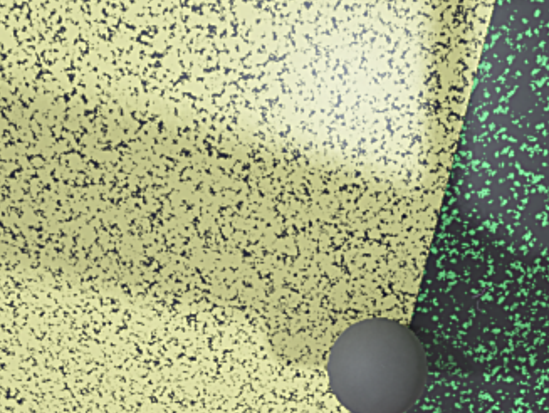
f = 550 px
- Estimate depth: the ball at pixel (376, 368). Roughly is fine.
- 0.19 meters
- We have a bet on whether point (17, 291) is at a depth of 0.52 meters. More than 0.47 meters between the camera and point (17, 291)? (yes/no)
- no
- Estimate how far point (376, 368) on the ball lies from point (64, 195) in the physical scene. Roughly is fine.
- 0.14 meters
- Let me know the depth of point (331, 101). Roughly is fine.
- 0.2 meters
